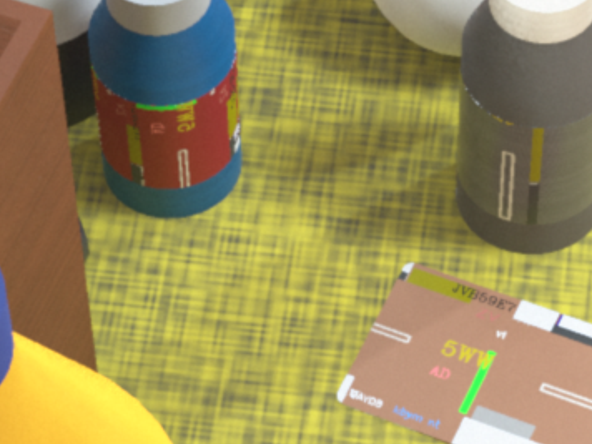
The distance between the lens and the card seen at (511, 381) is 87.9 cm.
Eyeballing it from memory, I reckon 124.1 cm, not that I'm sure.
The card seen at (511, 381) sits 87.9 cm from the camera.
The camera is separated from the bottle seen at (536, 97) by 84.9 cm.
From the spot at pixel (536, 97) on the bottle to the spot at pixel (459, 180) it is 6.3 cm.
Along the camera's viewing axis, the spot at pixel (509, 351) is 88.5 cm out.
